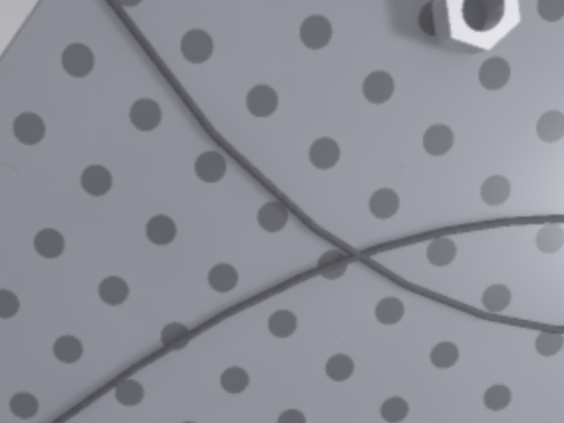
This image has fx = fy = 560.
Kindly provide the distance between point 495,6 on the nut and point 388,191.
7.9 cm.

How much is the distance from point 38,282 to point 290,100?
12.9 cm.

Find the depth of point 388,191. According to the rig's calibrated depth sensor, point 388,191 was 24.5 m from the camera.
Roughly 24.5 cm. The 24.5 m figure must have the wrong number or unit.

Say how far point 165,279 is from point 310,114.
9.1 cm.

